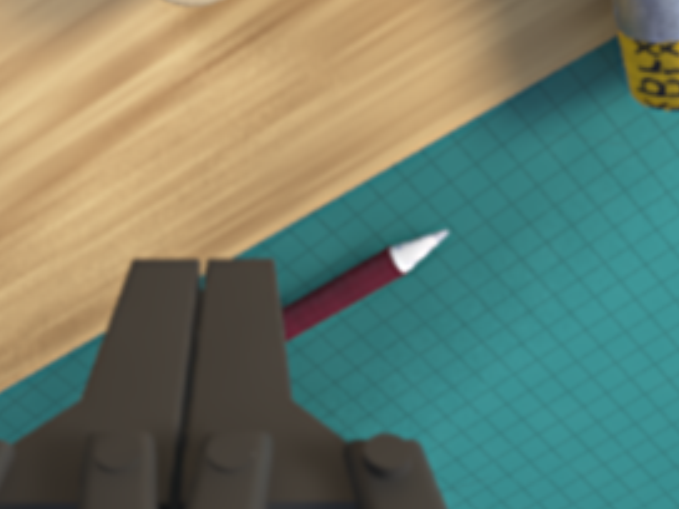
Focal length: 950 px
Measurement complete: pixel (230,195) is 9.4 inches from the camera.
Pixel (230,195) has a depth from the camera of 9.4 inches.
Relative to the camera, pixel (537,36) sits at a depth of 8.7 inches.
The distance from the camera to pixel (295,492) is 3.7 inches.
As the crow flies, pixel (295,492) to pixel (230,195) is 6 inches.
